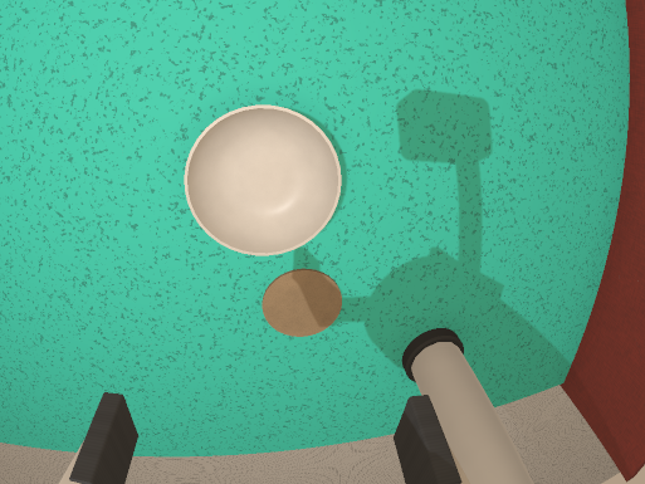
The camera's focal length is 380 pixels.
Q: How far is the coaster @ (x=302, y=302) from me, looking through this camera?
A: 44.5 centimetres
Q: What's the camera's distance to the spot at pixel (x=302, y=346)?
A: 47.8 centimetres
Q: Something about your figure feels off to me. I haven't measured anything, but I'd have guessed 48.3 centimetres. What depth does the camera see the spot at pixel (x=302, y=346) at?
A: 47.8 centimetres
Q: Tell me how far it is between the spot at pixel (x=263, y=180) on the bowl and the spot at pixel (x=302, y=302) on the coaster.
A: 15.4 centimetres
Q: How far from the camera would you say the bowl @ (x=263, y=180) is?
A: 37.7 centimetres
